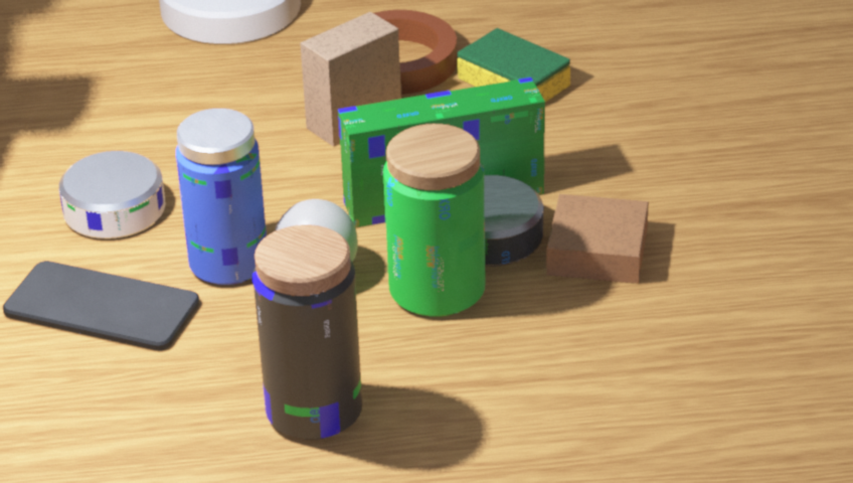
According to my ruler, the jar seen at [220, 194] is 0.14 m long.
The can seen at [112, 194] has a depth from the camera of 1.7 m.
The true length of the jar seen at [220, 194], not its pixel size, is 0.14 m.
